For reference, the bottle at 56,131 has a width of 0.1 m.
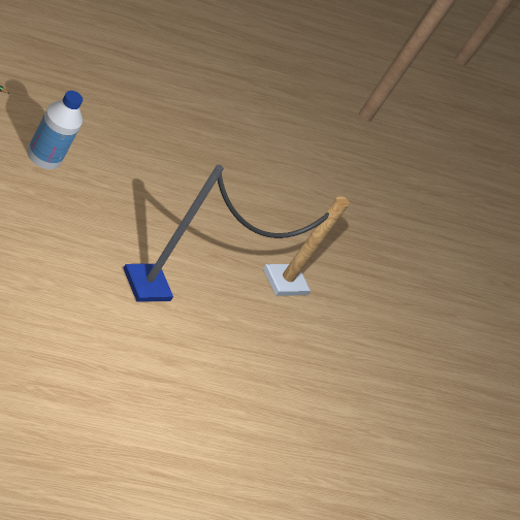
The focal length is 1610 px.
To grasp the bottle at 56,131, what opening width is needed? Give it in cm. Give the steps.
Real size ≈ 10.0 cm, as given
Answer: 10.0 cm
